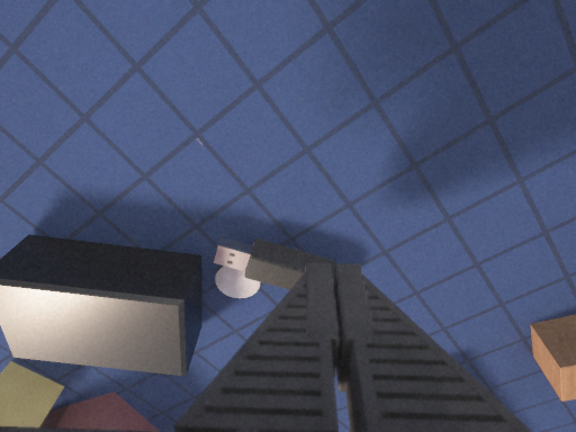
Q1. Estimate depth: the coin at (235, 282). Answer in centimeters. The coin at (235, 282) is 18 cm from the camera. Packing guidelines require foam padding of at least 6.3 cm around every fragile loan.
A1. 18

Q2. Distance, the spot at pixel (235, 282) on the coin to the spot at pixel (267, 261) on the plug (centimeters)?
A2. 3.2

